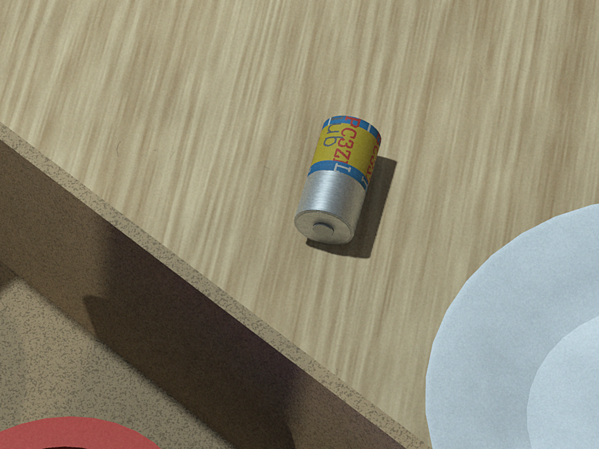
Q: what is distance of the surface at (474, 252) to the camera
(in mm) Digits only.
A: 1014
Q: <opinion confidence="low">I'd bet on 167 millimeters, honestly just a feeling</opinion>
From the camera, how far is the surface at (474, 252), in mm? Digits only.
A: 1014
